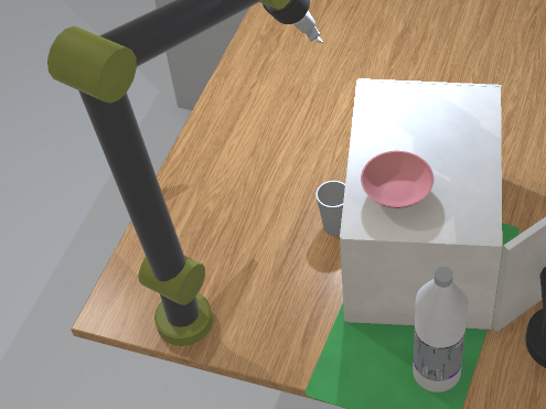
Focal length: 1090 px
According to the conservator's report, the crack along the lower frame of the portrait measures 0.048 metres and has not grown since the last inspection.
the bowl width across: 0.13 metres
